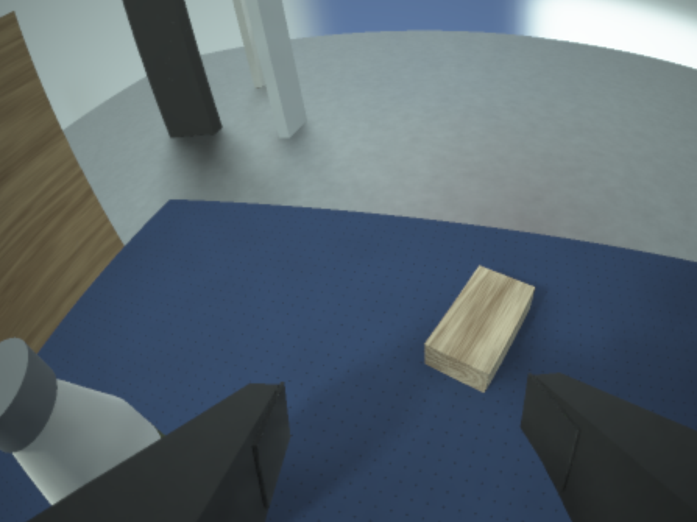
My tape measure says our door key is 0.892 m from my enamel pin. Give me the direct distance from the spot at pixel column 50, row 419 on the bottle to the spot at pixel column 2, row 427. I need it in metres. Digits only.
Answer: 0.016
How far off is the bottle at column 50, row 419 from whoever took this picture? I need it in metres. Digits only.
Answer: 0.082
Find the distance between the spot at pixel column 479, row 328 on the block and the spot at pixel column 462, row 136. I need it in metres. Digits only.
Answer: 1.731
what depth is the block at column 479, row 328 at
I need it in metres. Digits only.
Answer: 0.221
